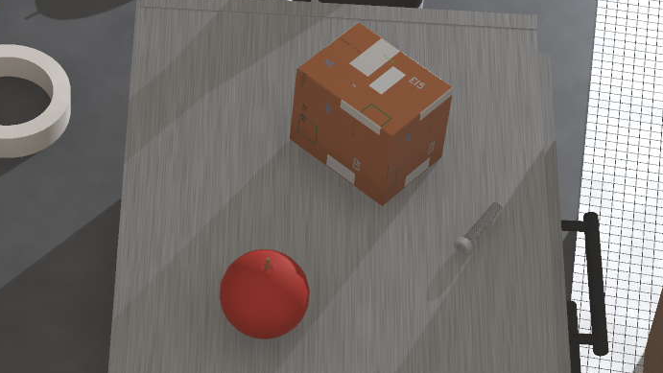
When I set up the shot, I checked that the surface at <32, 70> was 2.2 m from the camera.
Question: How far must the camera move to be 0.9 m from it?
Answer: 1.3 m.

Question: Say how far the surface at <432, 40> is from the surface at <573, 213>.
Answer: 0.3 m.

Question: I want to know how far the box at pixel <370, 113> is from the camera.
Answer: 1.8 m.

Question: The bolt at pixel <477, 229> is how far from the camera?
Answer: 1.8 m.

